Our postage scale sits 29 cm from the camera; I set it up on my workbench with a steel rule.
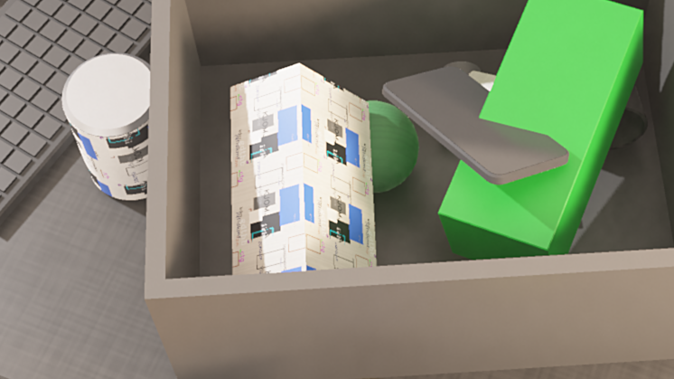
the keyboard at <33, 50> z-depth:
121.8 cm
